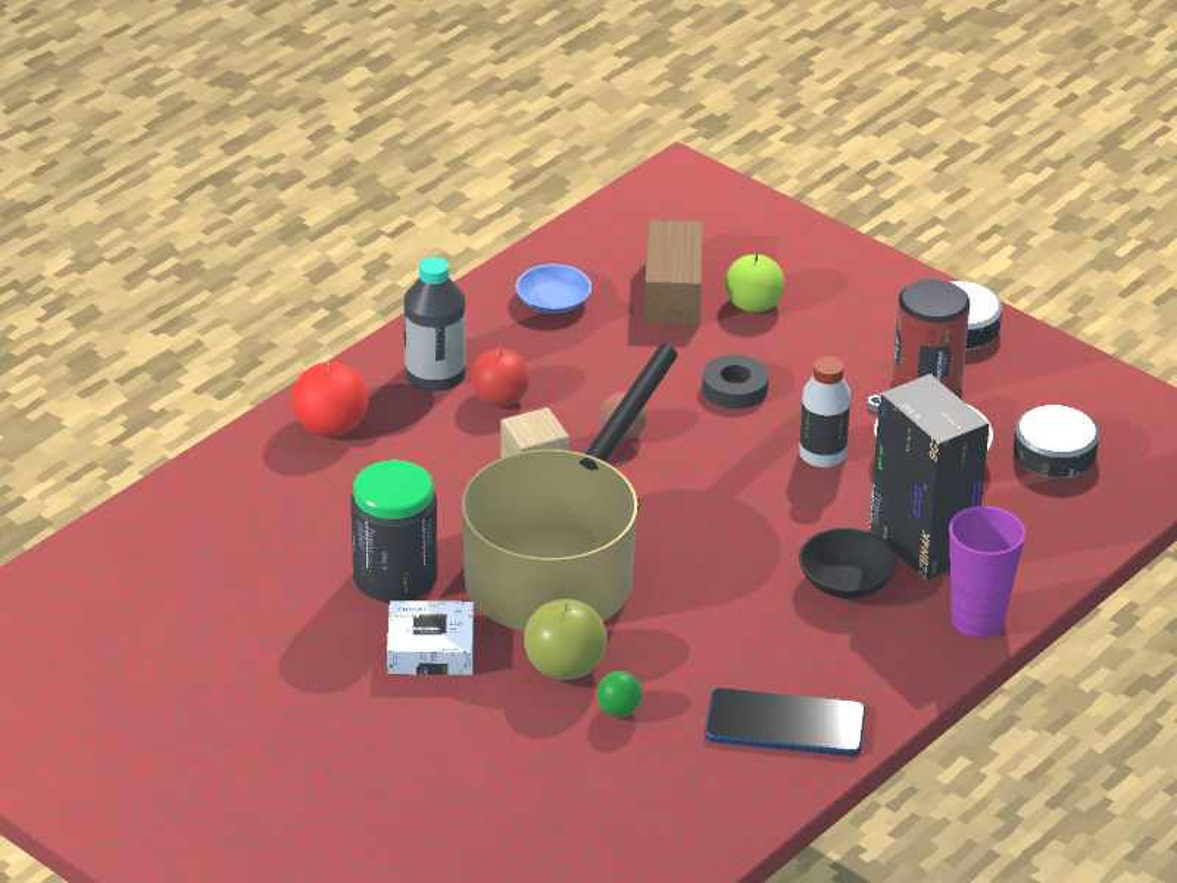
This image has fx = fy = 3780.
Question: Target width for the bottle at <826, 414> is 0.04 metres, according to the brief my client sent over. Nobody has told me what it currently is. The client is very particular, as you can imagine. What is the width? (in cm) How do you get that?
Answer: Distance from the camera ≈ 381.9 cm
Opposite edges: (801, 409), (848, 412)
Size in pixels = √((848 - 801)² + (412 - 409)²) = 47 px
Actual size = distance from the camera · size in pixels / focal length = 381.9 · 47 / 3780 = 4.7 cm
